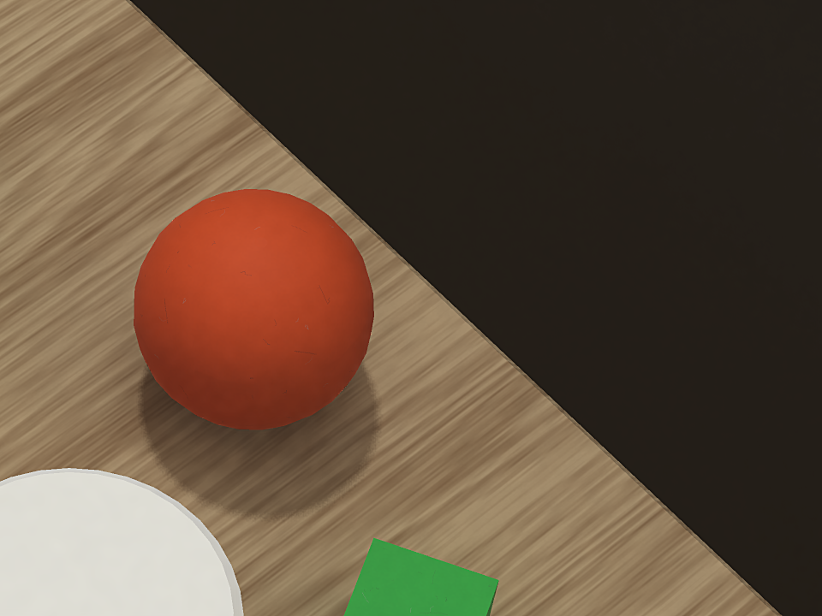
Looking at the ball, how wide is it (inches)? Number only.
2.2
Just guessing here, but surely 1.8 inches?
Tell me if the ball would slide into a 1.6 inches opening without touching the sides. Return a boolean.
False
